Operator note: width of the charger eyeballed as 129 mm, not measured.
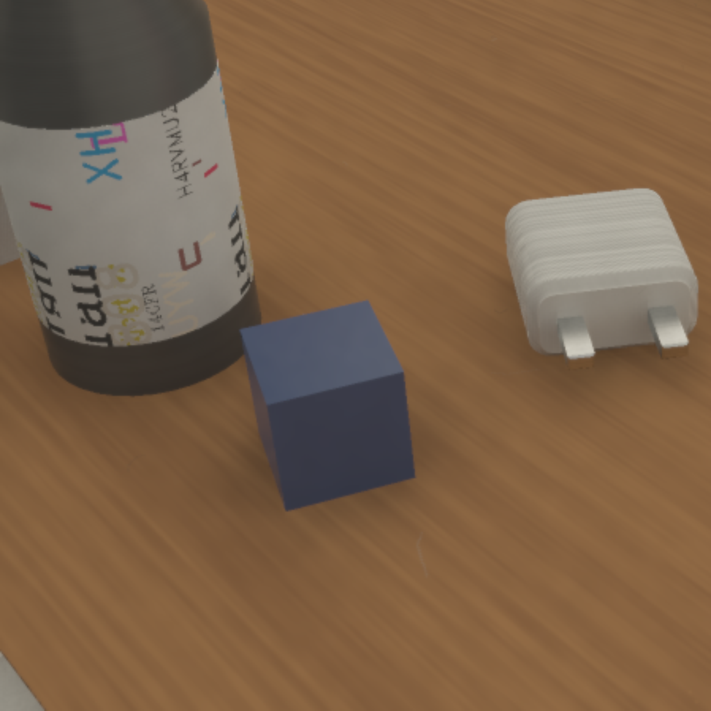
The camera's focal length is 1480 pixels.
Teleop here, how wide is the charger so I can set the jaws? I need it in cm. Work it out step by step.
Depth ≈ 35.5 cm
Opposite edges: (516, 289), (690, 268)
Size in pixels = √((690 − 516)² + (289 − 268)²) = 175 px
Physical size = depth × size in pixels / focal length = 35.5 × 175 / 1480 = 4.2 cm
